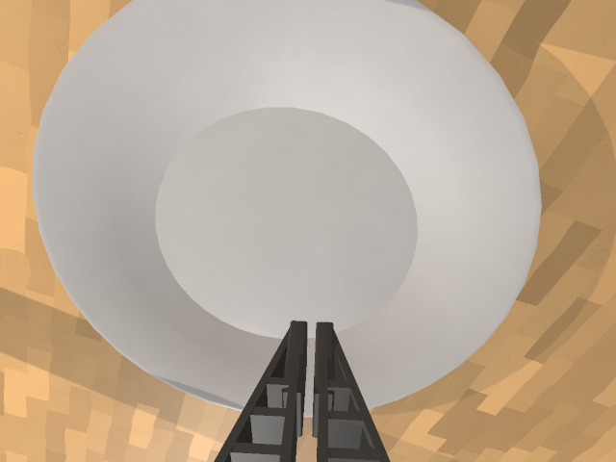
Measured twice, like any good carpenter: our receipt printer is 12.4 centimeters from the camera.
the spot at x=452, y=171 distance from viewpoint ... 17.6 centimeters
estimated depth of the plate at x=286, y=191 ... 19.2 centimeters
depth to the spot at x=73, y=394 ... 28.2 centimeters
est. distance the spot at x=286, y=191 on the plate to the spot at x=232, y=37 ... 7.3 centimeters
